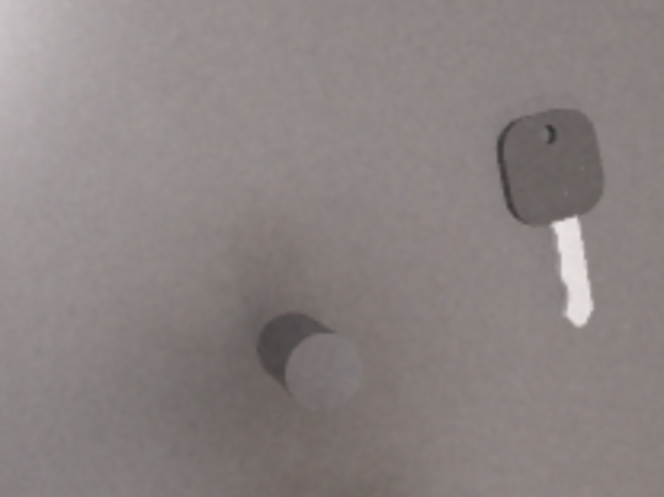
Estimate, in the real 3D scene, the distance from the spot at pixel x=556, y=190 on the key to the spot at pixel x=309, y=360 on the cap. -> around 70mm
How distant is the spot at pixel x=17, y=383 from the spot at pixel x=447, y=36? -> around 113mm
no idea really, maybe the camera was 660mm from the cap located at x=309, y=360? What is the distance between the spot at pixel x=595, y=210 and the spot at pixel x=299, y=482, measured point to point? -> around 88mm
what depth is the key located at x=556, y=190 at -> around 214mm
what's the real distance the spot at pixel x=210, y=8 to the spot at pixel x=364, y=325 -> around 72mm
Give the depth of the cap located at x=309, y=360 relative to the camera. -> around 180mm
